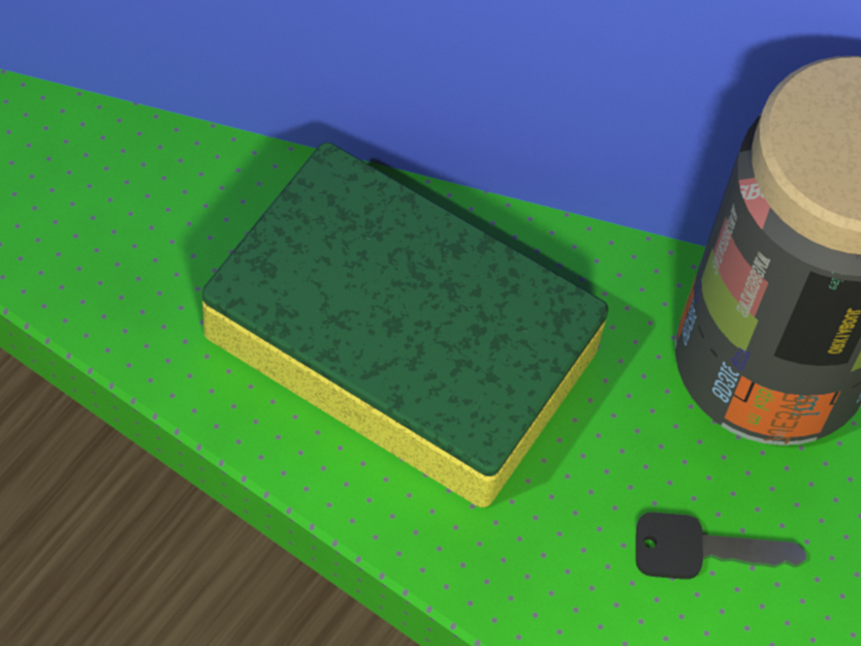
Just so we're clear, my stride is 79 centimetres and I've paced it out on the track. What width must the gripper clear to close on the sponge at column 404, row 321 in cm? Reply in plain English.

Somewhere near 7.4 centimetres.

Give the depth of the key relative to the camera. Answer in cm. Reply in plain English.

The camera is 67.2 centimetres from the key.

